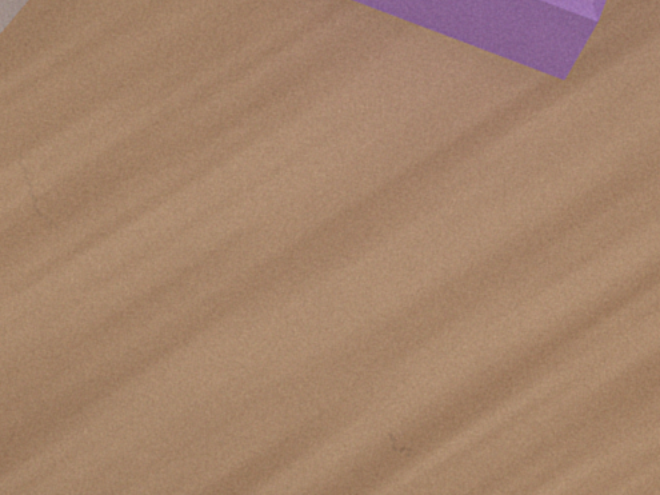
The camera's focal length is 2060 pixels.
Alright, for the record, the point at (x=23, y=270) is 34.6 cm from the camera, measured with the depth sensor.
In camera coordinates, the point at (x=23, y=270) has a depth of 34.6 cm.
